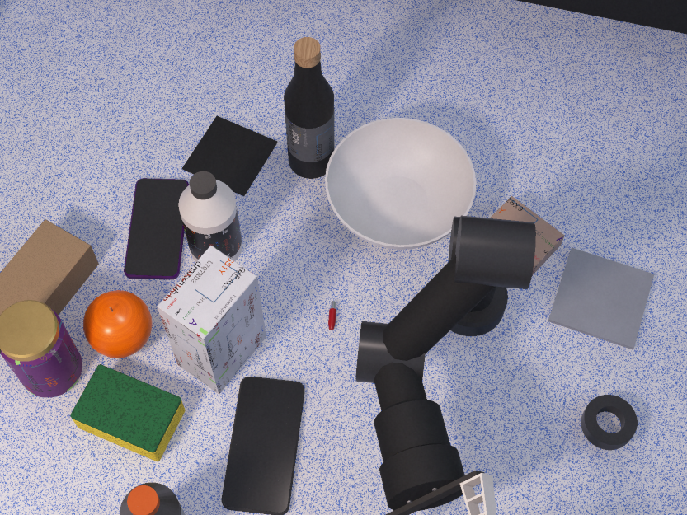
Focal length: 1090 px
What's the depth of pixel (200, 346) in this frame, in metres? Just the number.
1.15

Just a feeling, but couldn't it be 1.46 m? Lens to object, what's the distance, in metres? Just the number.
1.15

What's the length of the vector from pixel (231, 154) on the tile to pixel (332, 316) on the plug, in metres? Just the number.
0.27

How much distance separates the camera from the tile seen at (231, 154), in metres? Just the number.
1.42

